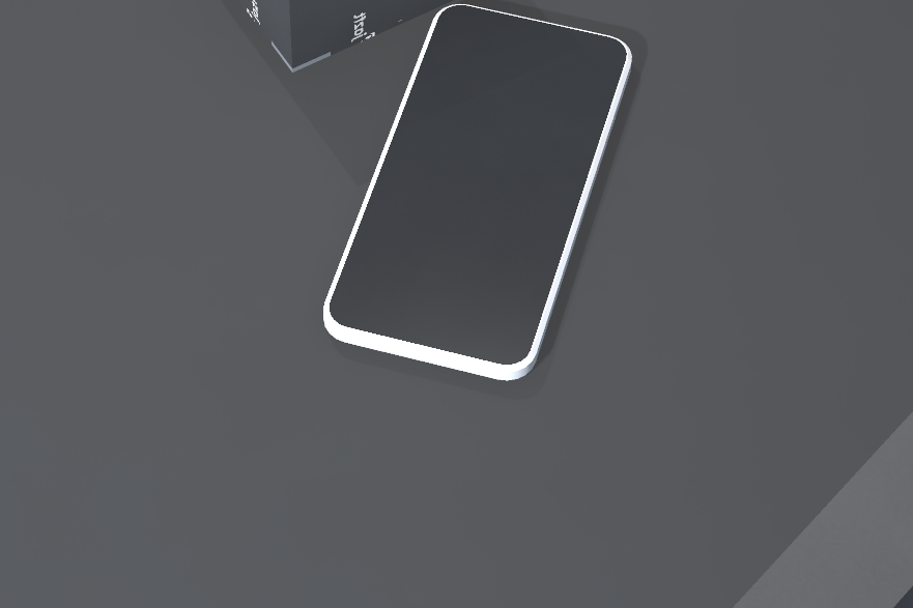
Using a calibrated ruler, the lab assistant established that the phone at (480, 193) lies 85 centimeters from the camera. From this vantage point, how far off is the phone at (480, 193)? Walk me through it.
Distance = 85.0 cm, as given
No estimate is needed, so the answer is 85.0 cm.
